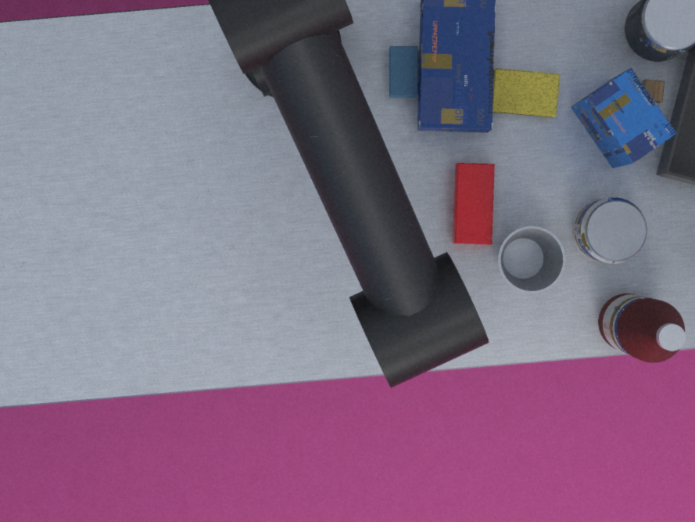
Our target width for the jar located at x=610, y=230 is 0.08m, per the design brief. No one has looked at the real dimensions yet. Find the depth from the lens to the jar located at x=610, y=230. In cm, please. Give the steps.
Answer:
Actual size ≈ 9.5 cm
Edges: (572, 230), (646, 230)
Size in the image = 646 - 572 = 74 px
Focal length ≈ 1620 px
Distance = focal length · actual size / size in the image = 1620 · 9.5 / 74 = 208.0 cm
